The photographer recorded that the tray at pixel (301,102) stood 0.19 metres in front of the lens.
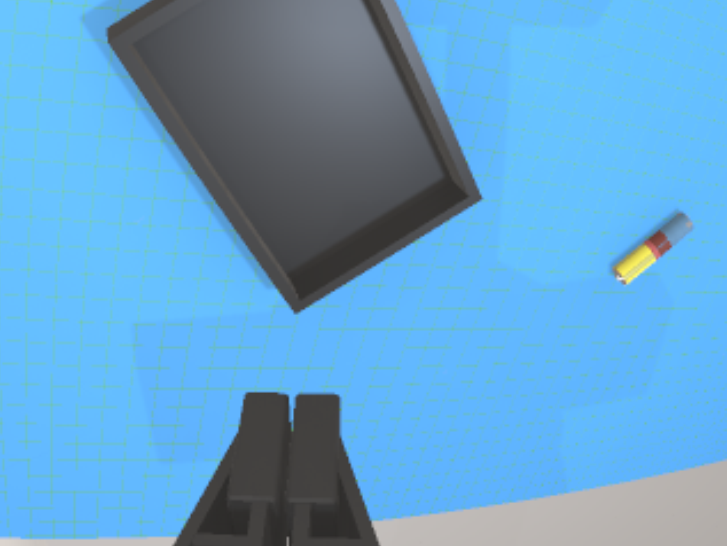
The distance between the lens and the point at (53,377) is 0.212 metres.
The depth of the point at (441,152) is 0.212 metres.
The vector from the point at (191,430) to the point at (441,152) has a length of 0.121 metres.
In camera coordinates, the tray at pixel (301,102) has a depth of 0.19 metres.
